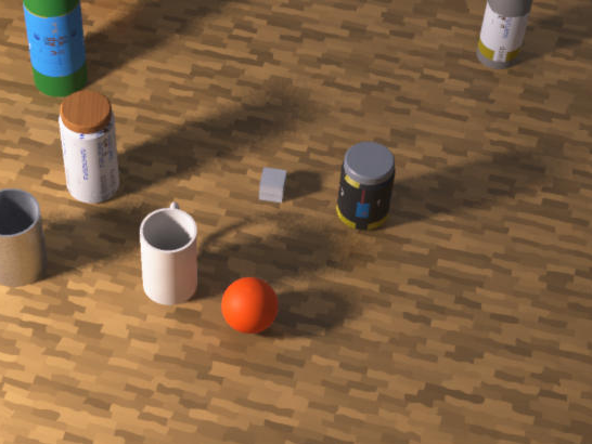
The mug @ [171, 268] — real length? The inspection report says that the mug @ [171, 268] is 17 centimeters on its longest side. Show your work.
Physical size ≈ 17.0 cm (from the question)
Answer: 17.0 cm
